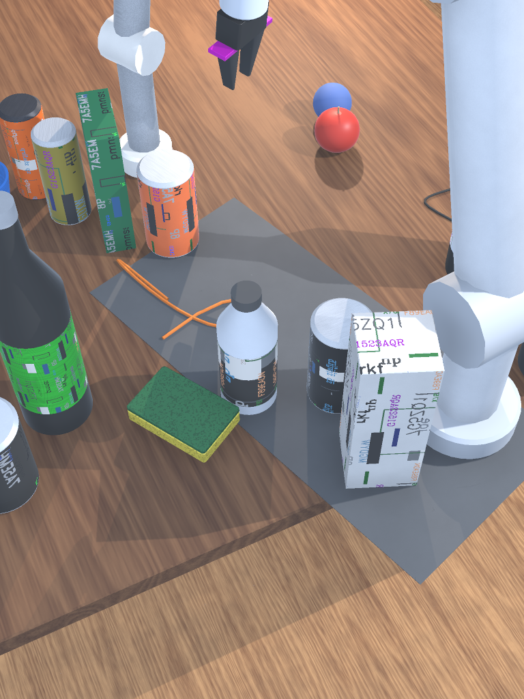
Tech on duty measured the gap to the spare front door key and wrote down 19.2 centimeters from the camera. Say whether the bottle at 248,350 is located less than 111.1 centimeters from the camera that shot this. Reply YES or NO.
YES
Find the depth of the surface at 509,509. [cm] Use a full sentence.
The z-distance from the camera to the surface at 509,509 is 175.9 centimeters.
